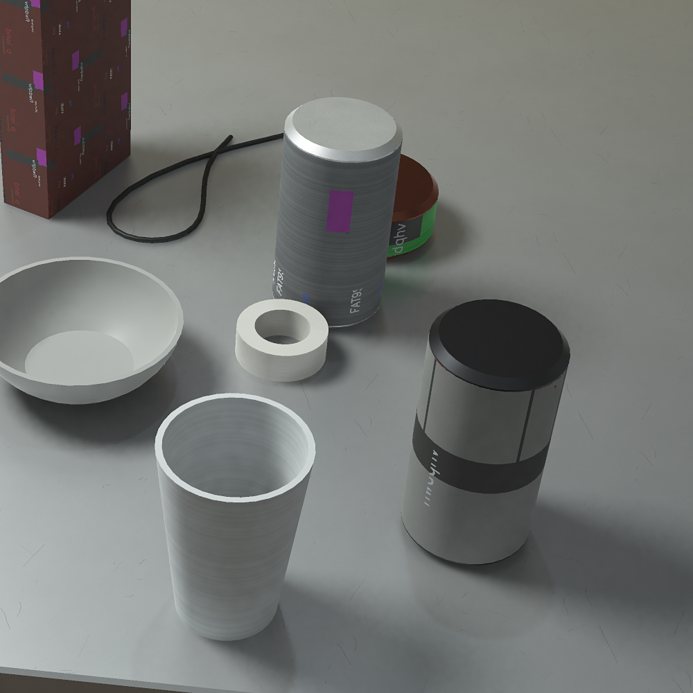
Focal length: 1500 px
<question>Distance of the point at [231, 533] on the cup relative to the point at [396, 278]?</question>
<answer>32.5 centimetres.</answer>
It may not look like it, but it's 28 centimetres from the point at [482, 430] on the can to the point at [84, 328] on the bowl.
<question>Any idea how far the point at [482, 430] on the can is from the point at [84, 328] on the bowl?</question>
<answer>28 centimetres.</answer>
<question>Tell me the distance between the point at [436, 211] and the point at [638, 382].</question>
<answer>20 centimetres.</answer>
